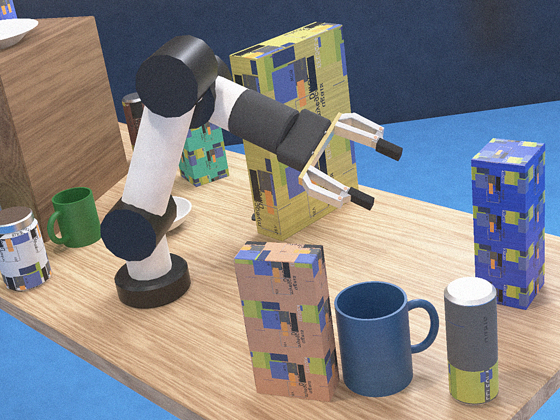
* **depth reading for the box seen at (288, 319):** 91.4 centimetres.
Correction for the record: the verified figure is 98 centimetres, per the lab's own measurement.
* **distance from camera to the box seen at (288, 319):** 98 centimetres.
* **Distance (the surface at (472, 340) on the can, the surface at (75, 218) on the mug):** 78.1 centimetres.
